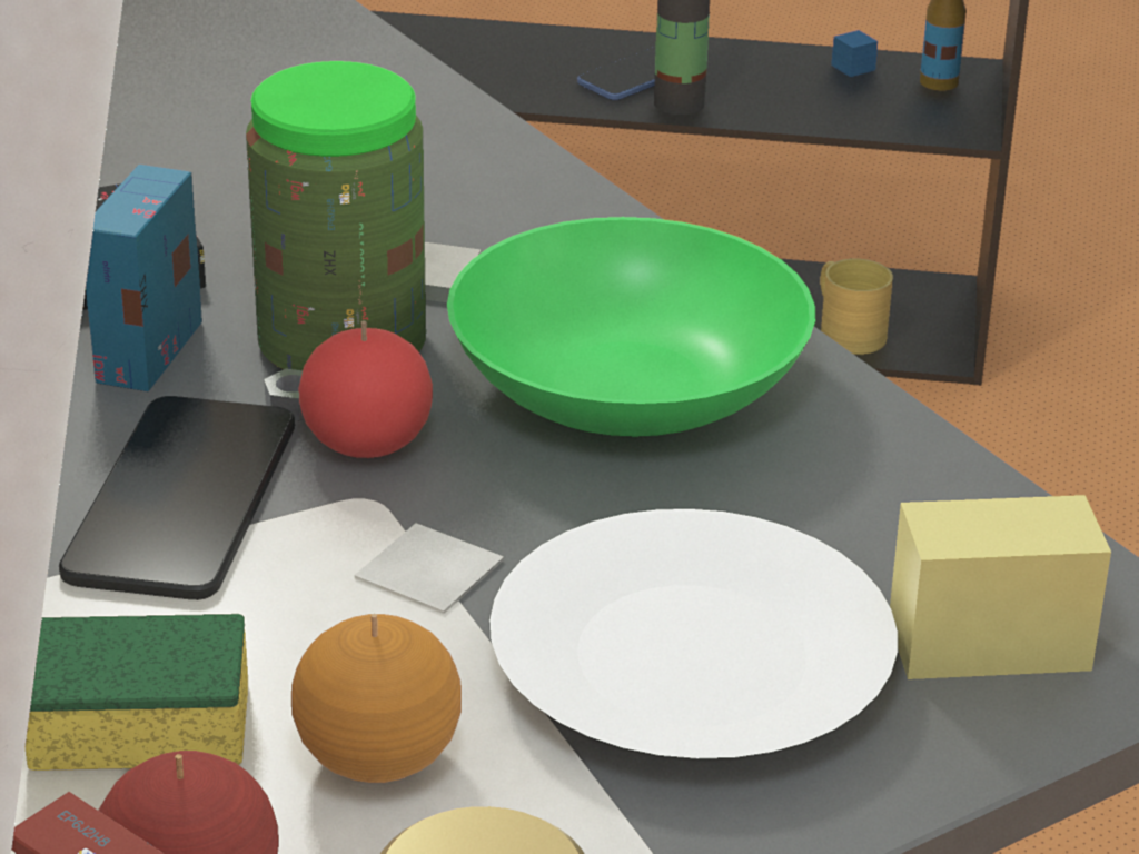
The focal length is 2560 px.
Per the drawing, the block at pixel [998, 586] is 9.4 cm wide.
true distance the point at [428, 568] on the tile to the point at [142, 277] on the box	22.6 cm
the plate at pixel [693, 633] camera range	115.1 cm
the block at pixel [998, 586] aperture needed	9.4 cm
